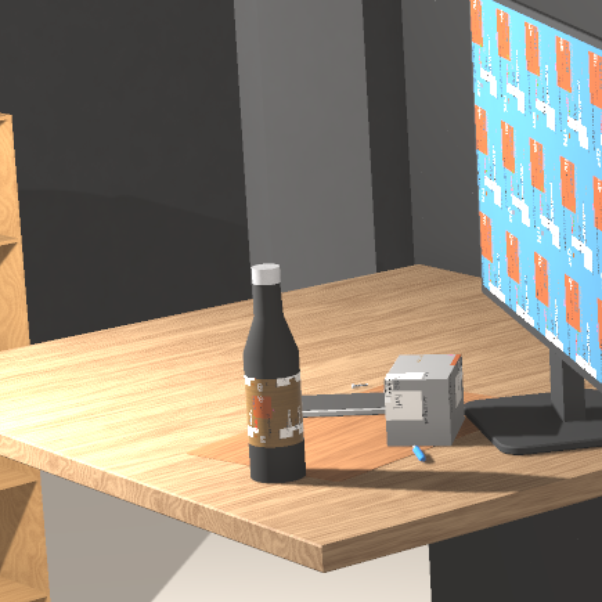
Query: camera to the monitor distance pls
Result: 3.34m
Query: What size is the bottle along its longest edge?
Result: 0.24m
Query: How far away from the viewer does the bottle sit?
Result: 3.23m
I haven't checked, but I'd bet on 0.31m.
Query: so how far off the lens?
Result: 3.23m
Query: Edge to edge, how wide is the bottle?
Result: 0.06m
